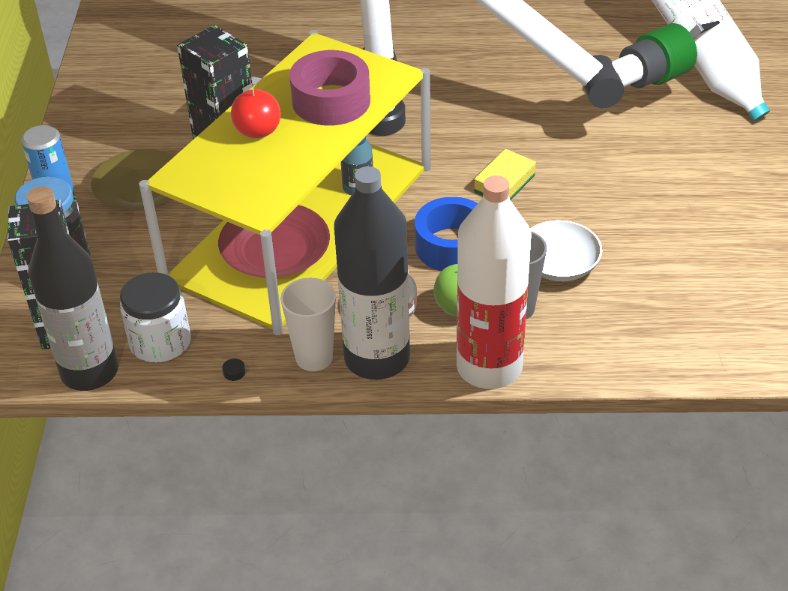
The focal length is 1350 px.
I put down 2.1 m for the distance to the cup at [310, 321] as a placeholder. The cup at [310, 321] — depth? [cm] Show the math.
Actual size ≈ 12.4 cm
Opposite edges: (308, 277), (308, 370)
Apparent size = 370 - 277 = 93 px
Depth = focal length · actual size / apparent size = 1350 · 12.4 / 93 = 180.0 cm
